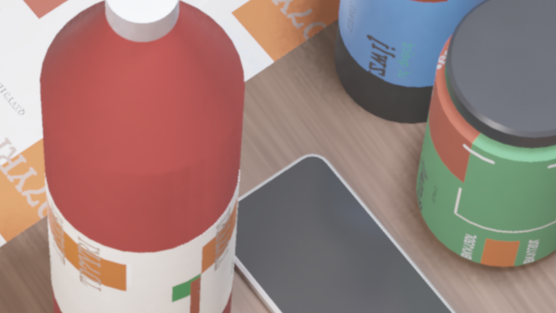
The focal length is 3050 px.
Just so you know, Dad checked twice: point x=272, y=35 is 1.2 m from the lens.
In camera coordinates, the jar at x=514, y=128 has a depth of 1.1 m.
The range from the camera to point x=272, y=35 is 1.2 m.
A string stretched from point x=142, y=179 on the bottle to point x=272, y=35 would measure 0.2 m.
